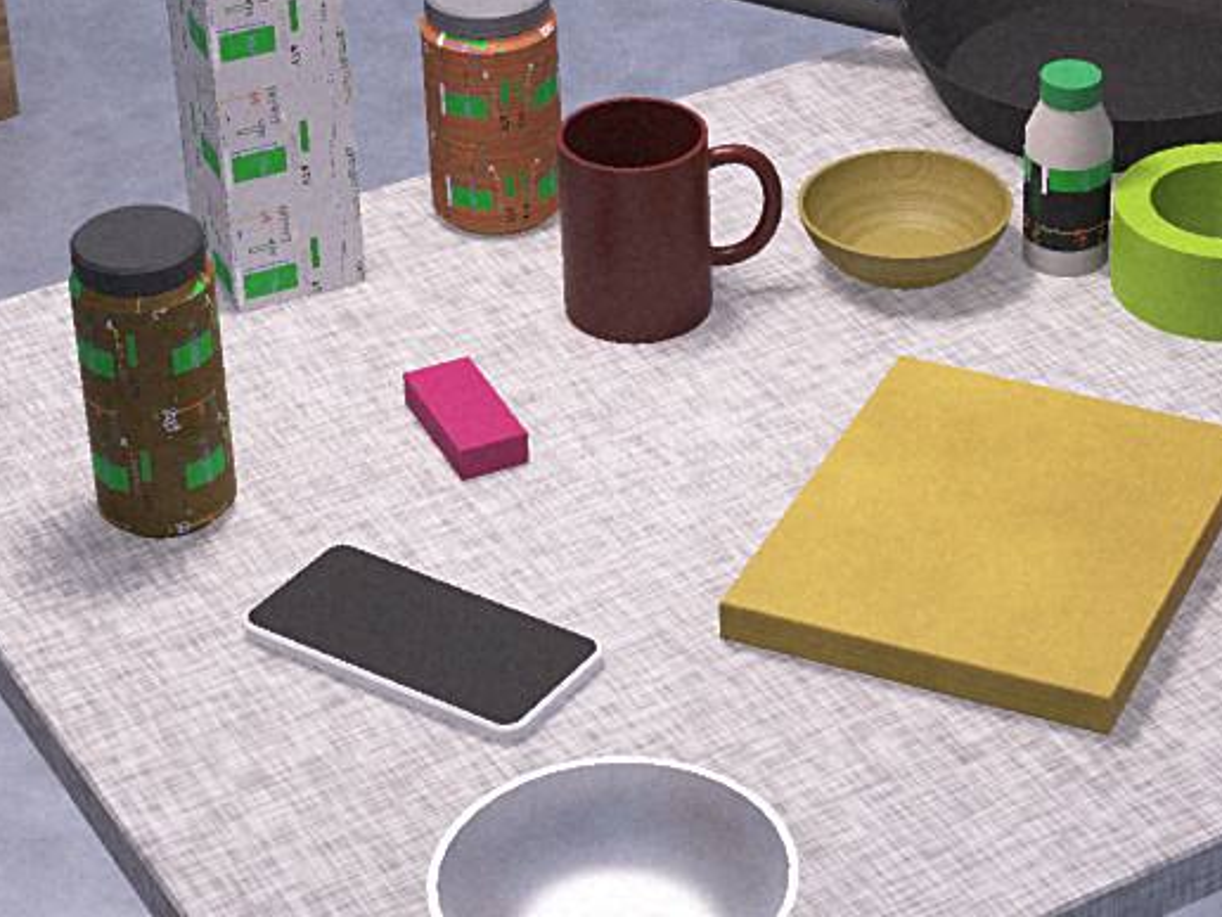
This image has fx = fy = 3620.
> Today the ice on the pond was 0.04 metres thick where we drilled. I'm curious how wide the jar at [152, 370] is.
About 0.06 metres
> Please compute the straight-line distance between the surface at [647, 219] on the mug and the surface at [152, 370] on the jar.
About 0.27 metres
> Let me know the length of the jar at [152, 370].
About 0.15 metres
